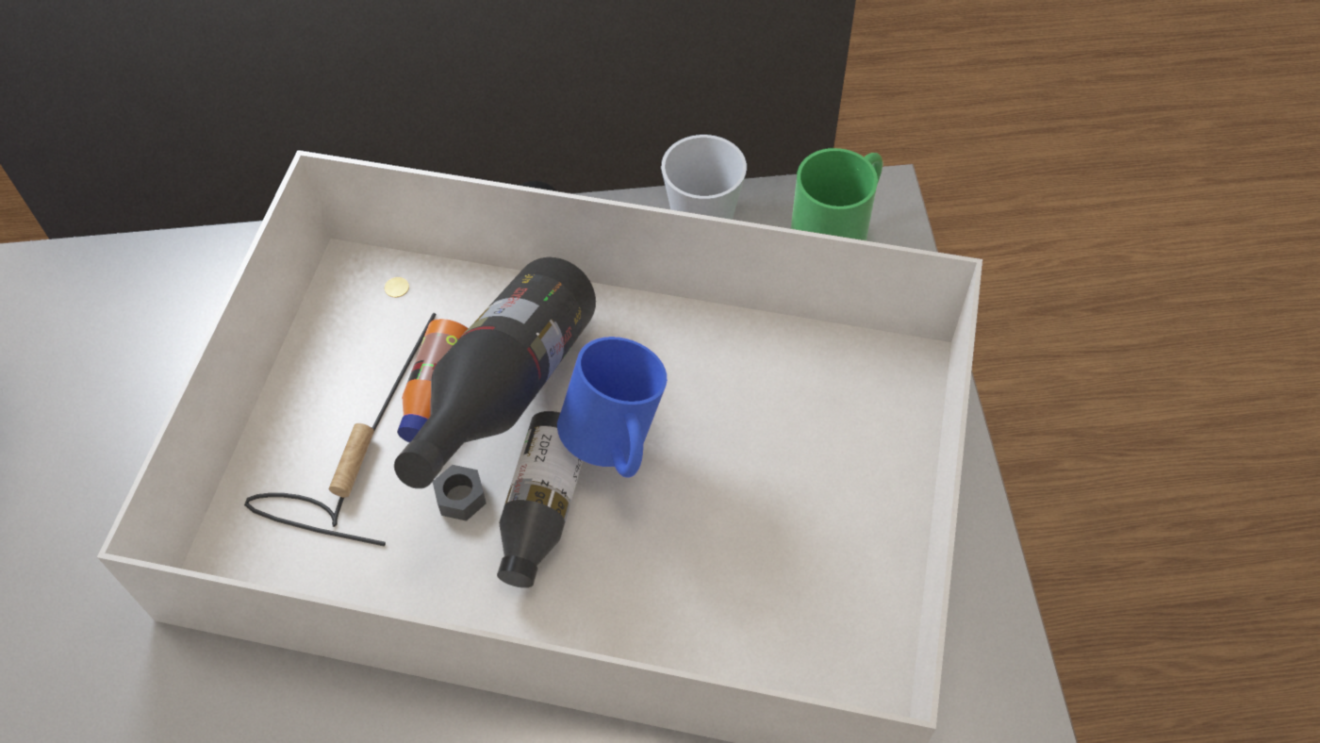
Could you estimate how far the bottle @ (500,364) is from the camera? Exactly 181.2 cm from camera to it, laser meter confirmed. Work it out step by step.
Distance ≈ 181.2 cm (your figure)
Answer: 181.2 cm
